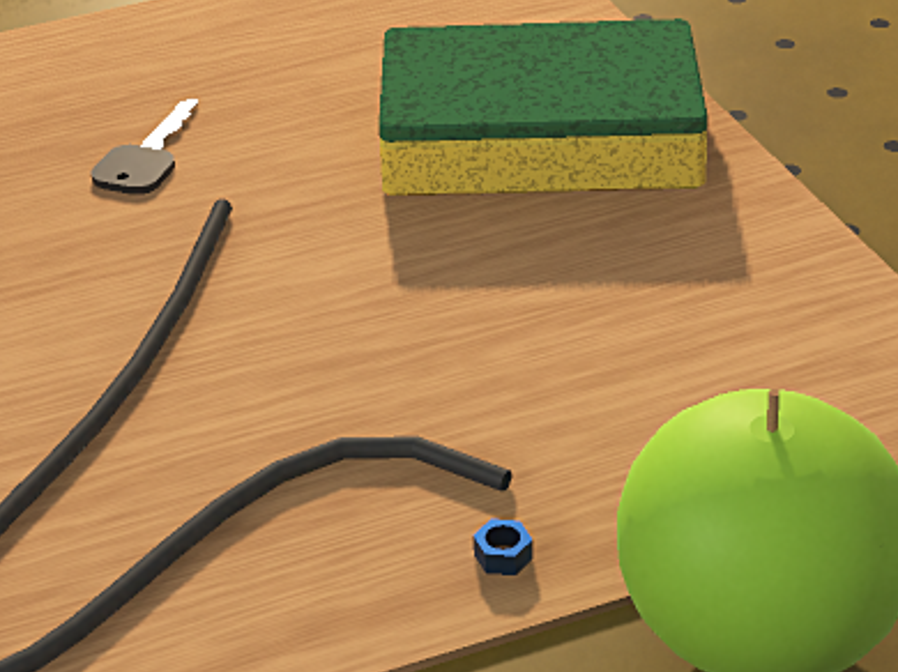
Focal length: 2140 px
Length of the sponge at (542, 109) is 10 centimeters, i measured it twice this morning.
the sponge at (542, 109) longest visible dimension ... 10 centimeters
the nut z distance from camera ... 53.5 centimeters
